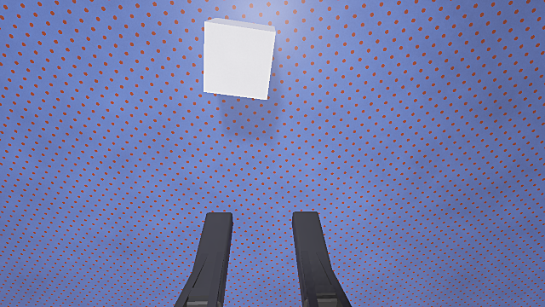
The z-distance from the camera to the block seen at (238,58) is 0.17 m.
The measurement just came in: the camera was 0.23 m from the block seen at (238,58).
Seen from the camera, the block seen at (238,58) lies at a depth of 0.23 m.
